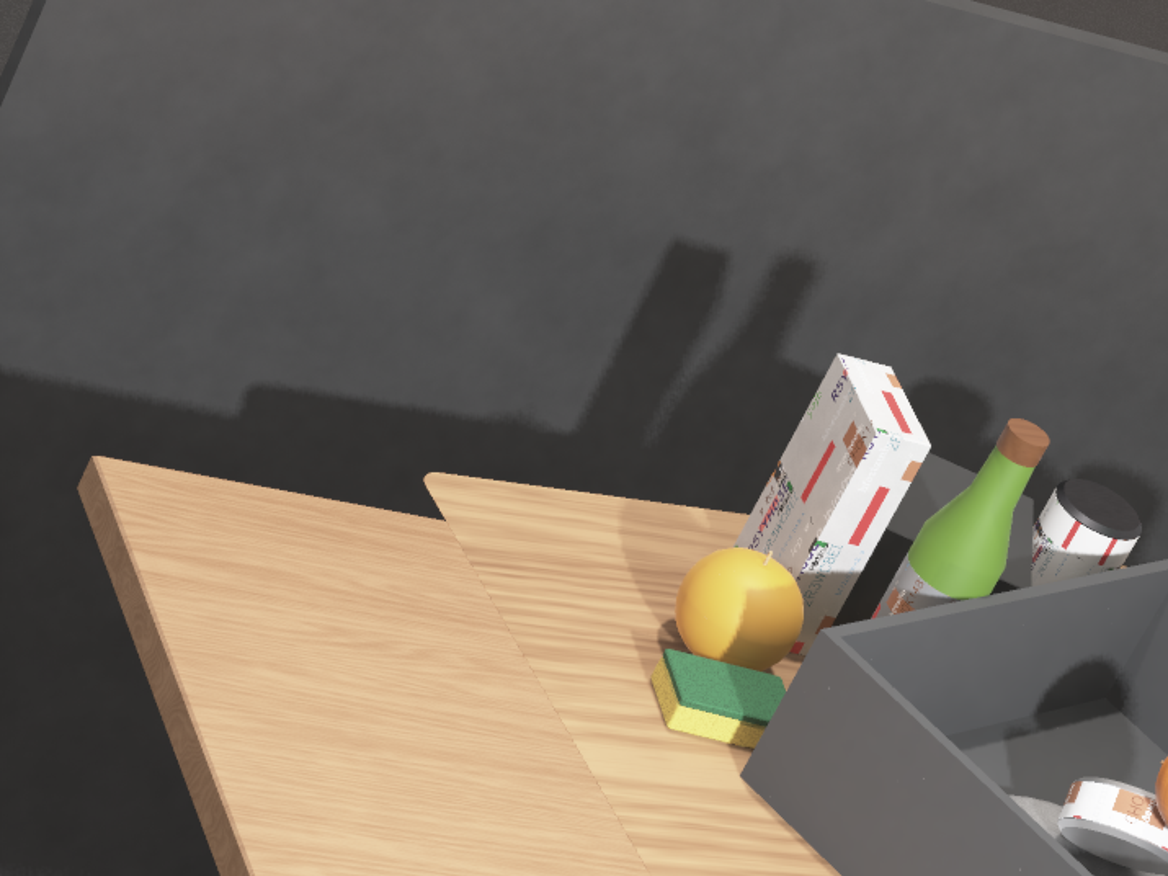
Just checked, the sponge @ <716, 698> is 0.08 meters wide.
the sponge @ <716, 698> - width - 0.08 meters
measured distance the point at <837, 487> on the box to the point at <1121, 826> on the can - 0.3 meters
